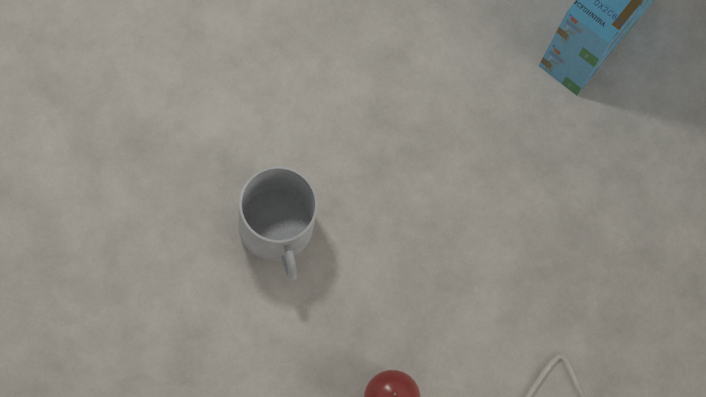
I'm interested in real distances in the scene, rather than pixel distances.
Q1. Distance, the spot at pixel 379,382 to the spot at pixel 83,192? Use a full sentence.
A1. In the real scene, the spot at pixel 379,382 and the spot at pixel 83,192 are separated by 0.43 m, point to point.

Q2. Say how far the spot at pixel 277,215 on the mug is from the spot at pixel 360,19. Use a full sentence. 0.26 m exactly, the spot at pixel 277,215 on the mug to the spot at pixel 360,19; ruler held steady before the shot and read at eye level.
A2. The direct distance between the spot at pixel 277,215 on the mug and the spot at pixel 360,19 works out to 0.26 m.

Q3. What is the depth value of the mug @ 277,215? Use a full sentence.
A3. Along the camera's viewing axis, the mug @ 277,215 is 2.61 m out.

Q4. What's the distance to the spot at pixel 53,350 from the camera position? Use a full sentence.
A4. Along the camera's viewing axis, the spot at pixel 53,350 is 2.57 m out.

